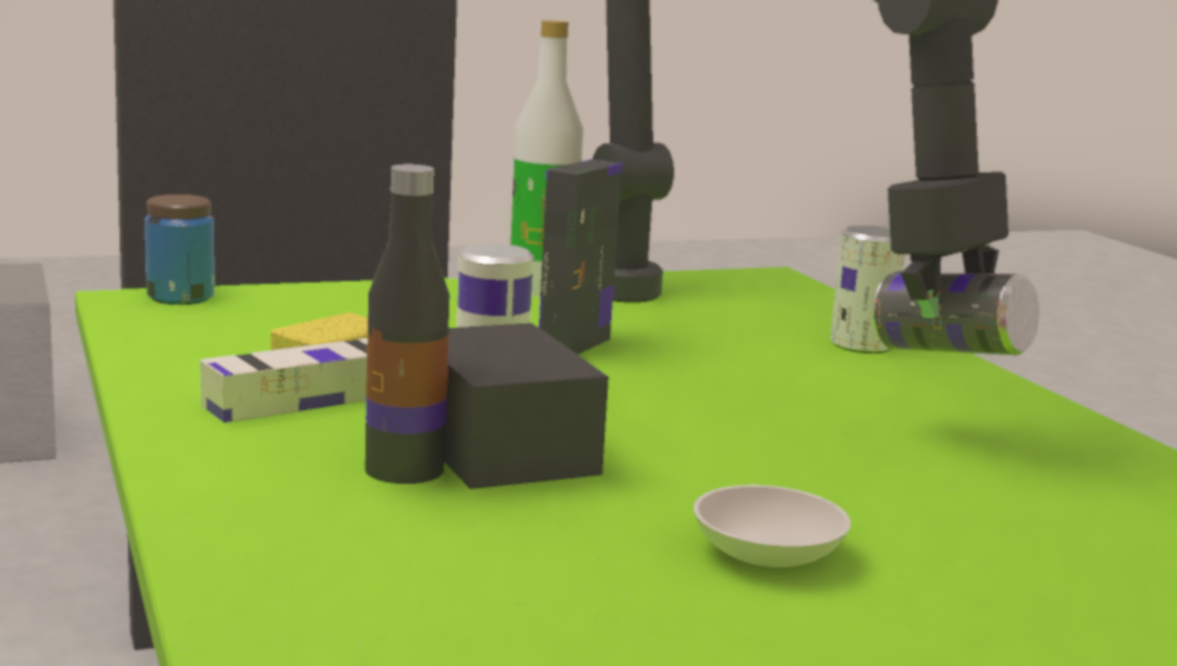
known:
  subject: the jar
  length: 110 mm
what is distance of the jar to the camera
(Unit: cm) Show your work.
True size: about 11.0 cm (from the question)
Edges: (179, 194), (179, 304)
Apparent size = 304 - 194 = 110 px
Focal length: about 1490 px
Depth = focal length * true size / apparent size = 1490 * 11.0 / 110 = 149.0 cm
